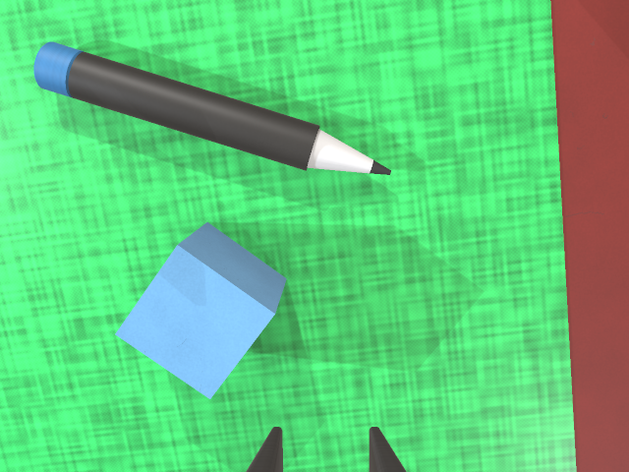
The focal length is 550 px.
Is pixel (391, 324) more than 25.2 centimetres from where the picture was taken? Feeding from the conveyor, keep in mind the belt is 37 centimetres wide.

no

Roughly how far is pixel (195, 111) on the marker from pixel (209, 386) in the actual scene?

9.3 centimetres

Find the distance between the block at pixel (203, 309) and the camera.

17.7 centimetres

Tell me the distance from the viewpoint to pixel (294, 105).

20.3 centimetres

